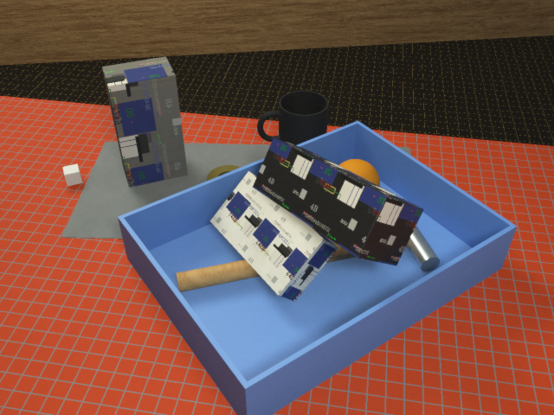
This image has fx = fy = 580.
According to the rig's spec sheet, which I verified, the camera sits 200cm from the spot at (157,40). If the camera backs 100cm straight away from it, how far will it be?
300cm.

